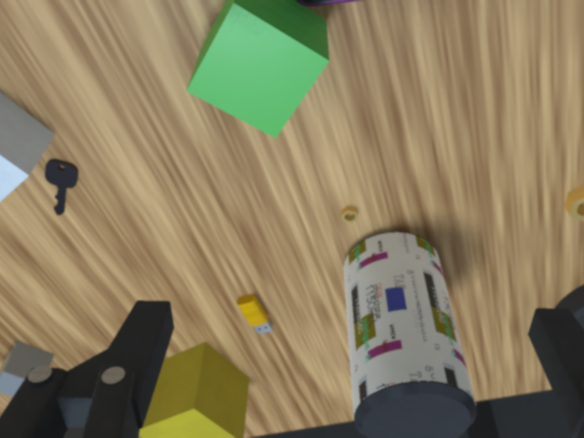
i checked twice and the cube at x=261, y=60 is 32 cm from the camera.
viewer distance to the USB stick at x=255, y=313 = 54 cm
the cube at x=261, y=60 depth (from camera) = 32 cm
